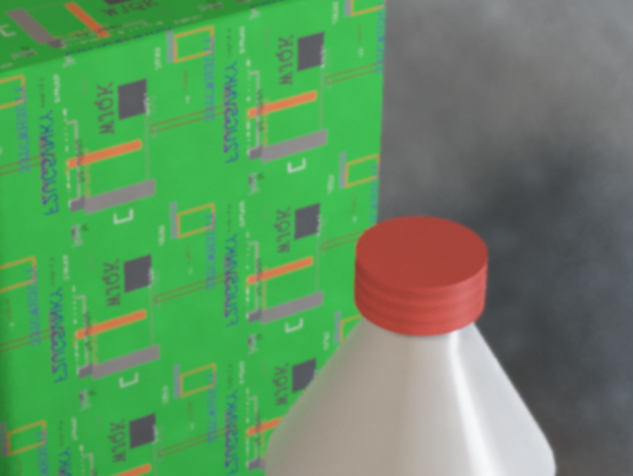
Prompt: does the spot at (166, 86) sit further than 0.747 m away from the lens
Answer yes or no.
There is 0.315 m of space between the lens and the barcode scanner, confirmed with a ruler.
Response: no

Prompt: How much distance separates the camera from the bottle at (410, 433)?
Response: about 0.492 m

